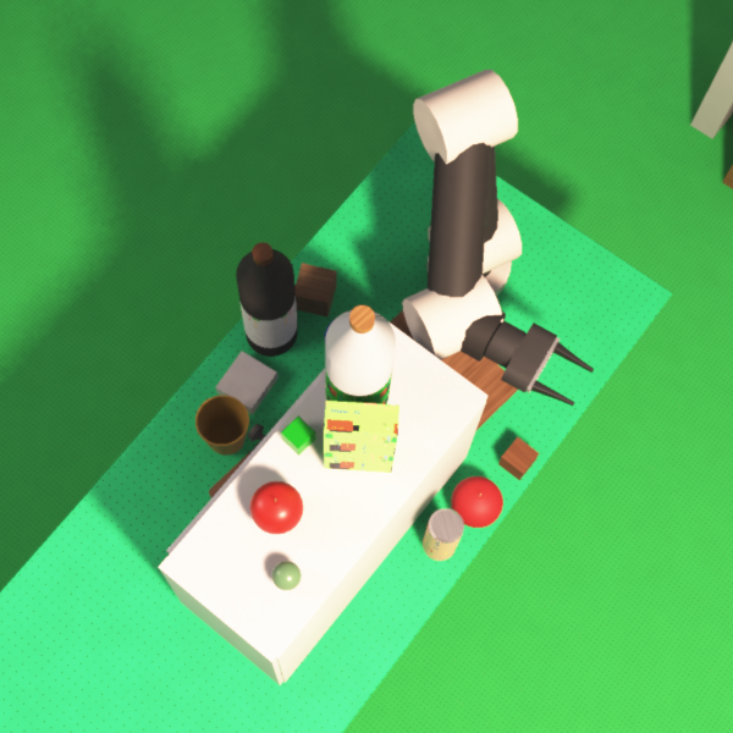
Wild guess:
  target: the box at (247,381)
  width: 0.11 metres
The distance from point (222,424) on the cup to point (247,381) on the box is 0.08 metres.
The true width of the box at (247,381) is 0.07 metres.
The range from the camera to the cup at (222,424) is 2.04 metres.
